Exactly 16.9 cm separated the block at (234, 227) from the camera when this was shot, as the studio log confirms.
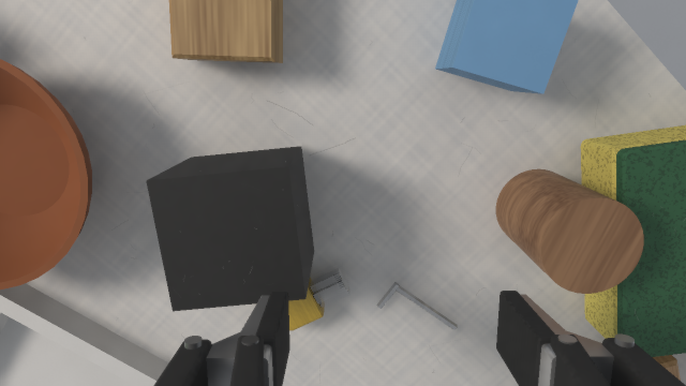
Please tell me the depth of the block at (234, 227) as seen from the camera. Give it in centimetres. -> 16.9 cm
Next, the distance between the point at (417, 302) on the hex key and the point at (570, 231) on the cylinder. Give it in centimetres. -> roughly 8.5 cm
